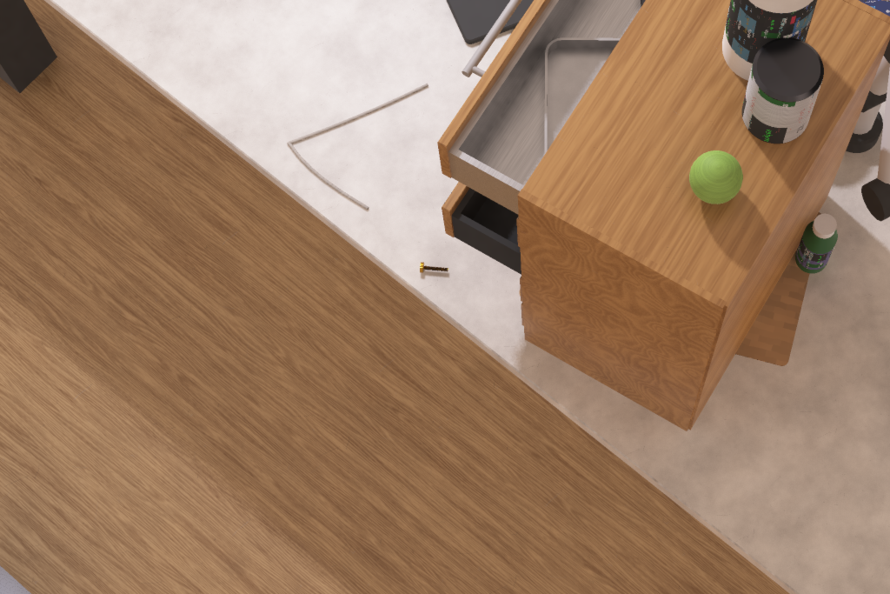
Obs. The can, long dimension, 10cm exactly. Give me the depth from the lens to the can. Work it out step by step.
True span = 10.0 cm (given)
Edges: (764, 141), (798, 39)
Span in pixels = √((798 - 764)² + (141 - 39)²) = 108 px
Focal length ≈ 1670 px
Depth = focal length · true span / span in pixels = 1670 · 10.0 / 108 = 154.6 cm
